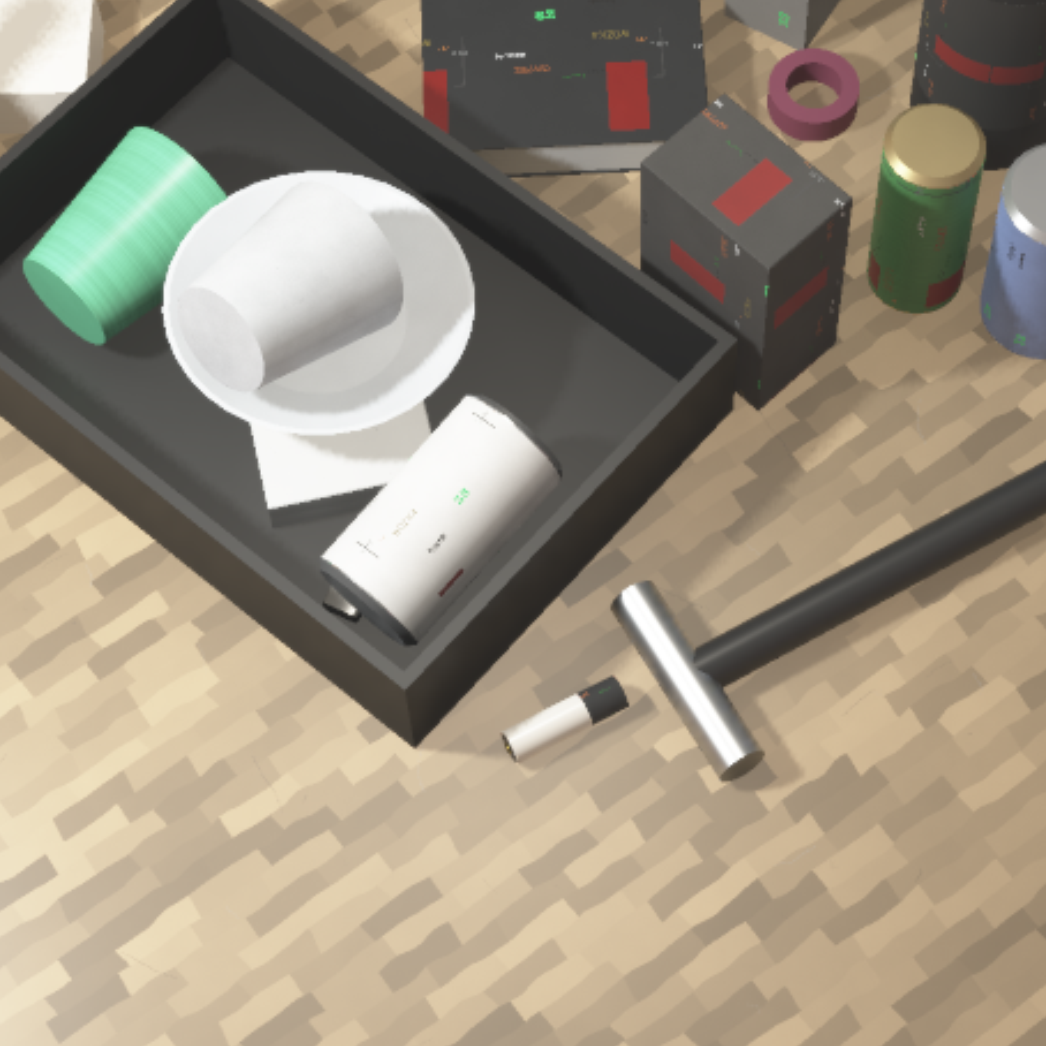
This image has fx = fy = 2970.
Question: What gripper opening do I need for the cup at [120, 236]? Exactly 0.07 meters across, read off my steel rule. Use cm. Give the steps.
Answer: Actual size = 7.0 cm (as stated)
No estimate is needed, so the answer is 7.0 cm.
